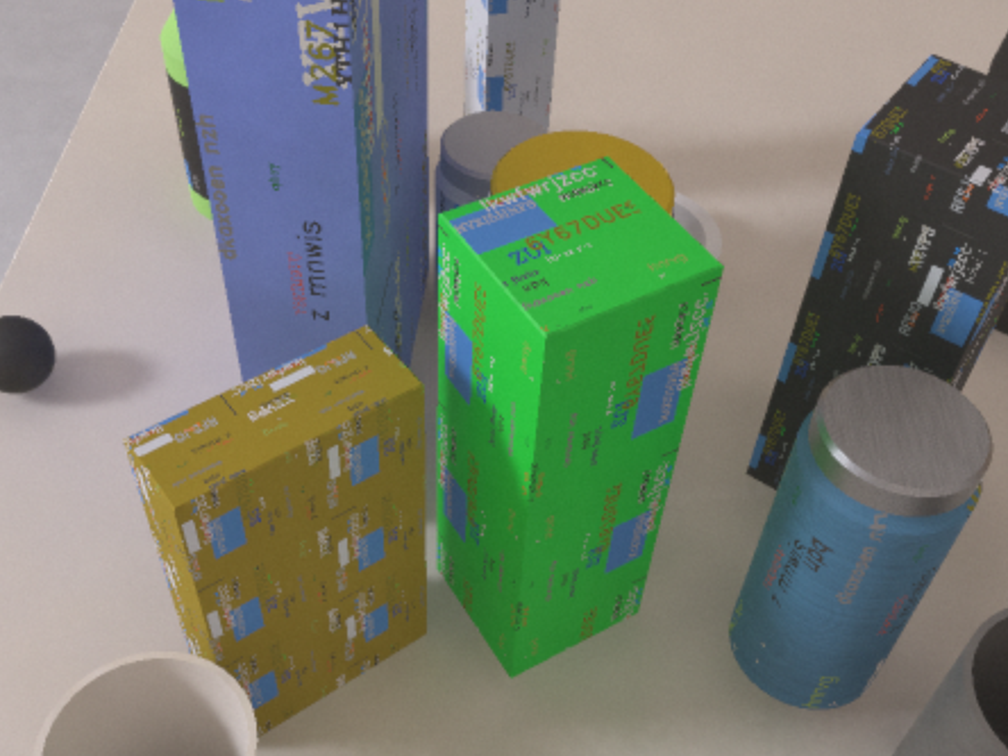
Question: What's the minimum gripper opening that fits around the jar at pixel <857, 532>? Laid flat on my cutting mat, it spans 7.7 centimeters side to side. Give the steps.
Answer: Physical size = 7.7 cm (your figure)
So the width is 7.7 cm.
